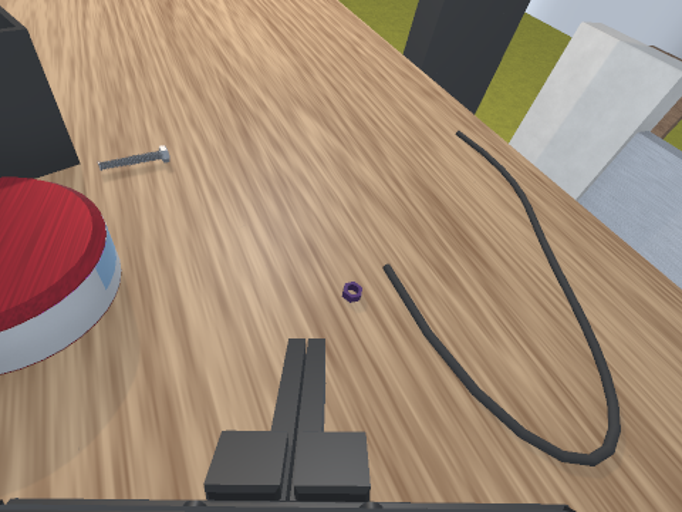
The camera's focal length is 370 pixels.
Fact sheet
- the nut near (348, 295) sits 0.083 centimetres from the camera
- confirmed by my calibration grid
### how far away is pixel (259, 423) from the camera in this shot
around 15 centimetres

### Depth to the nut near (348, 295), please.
Roughly 19.4 centimetres. The 0.083 centimetres figure must have the wrong number or unit.

